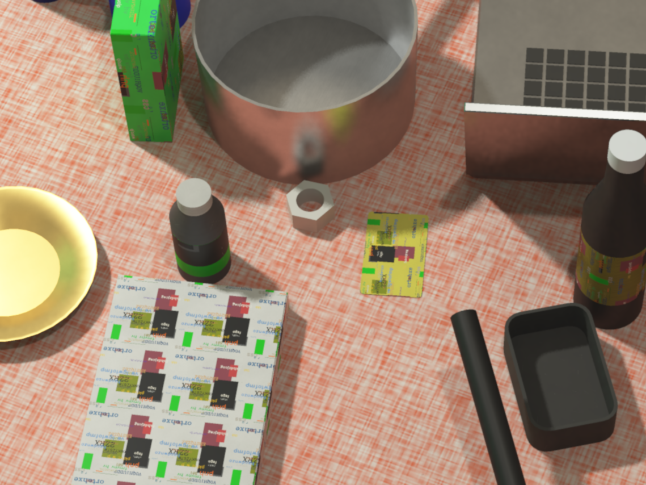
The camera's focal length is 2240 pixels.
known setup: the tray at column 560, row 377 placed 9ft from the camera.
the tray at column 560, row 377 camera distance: 9ft
